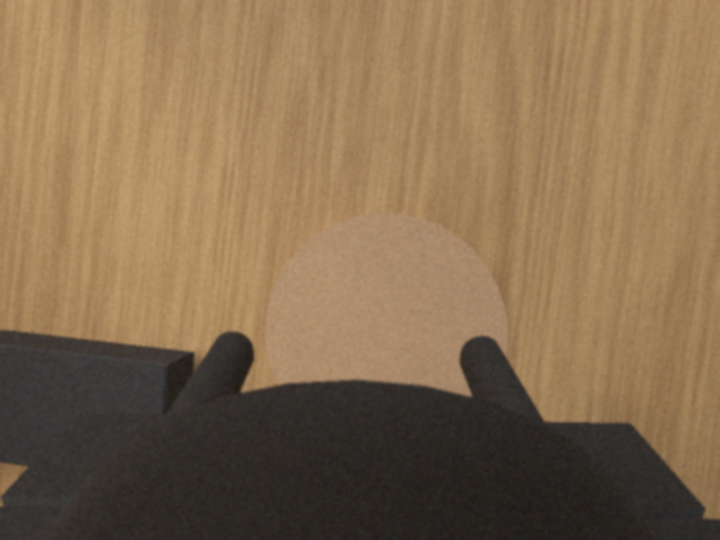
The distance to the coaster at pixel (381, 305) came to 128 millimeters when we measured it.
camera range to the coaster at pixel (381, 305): 128 millimeters
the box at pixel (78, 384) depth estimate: 119 millimeters
